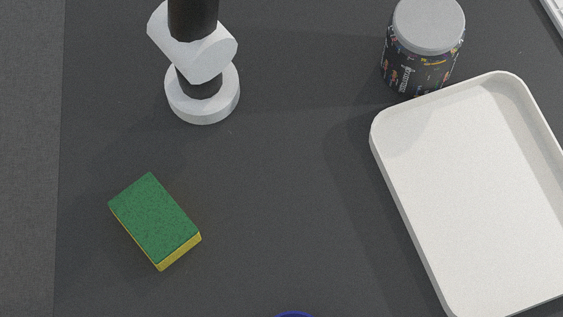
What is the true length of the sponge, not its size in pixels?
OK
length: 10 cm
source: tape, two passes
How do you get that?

Physical span ~ 10.0 cm (from the question)
There's nothing to calculate: the length is 10.0 cm.
